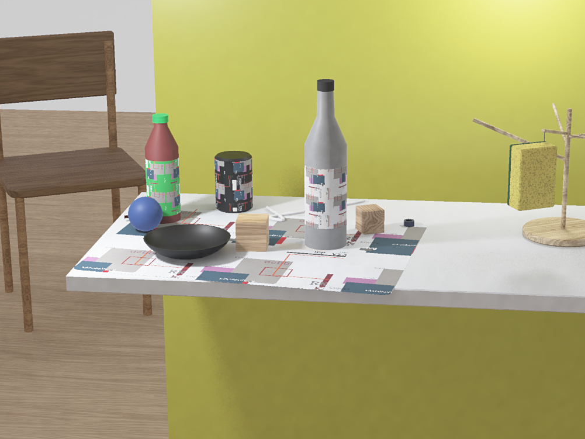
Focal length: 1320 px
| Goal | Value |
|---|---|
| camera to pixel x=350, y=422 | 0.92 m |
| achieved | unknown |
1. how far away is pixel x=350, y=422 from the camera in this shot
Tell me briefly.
Looks like 3.05 m.
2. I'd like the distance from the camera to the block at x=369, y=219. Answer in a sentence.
It's roughly 2.45 m from the lens.
